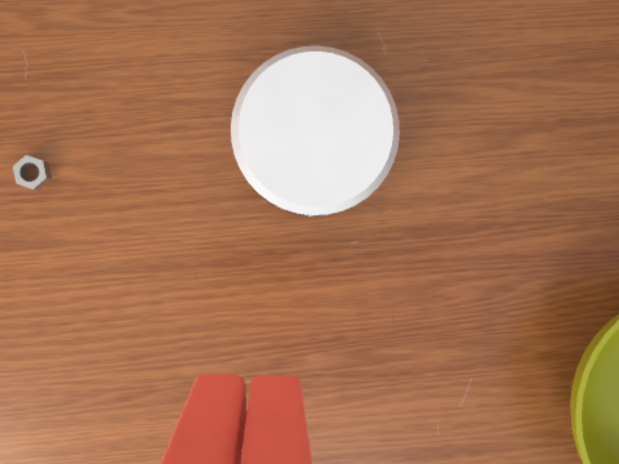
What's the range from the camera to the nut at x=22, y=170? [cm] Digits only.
31.4

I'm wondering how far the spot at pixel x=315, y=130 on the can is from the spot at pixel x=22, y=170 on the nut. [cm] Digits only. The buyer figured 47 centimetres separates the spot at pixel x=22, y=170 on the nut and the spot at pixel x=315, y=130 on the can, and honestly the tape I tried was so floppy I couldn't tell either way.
15.9

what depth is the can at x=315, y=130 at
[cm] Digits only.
29.3

